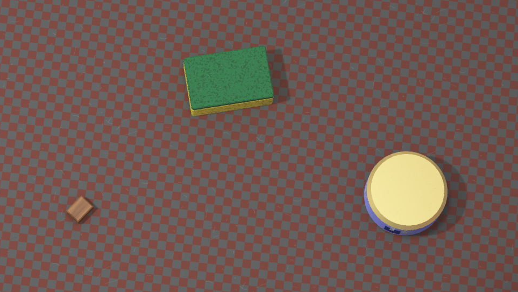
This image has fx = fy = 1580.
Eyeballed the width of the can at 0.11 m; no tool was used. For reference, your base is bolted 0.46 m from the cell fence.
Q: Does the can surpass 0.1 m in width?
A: nope
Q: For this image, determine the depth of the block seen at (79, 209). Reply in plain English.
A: About 1.68 m.
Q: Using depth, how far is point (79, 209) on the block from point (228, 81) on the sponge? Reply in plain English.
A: ~0.21 m
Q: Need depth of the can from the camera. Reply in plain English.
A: Its depth is about 1.66 m.
